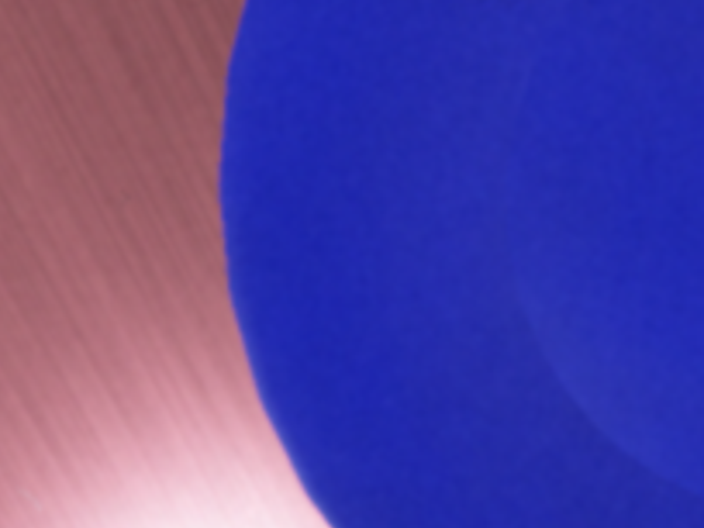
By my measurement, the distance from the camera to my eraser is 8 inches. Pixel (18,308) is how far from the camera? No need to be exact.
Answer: 9 inches
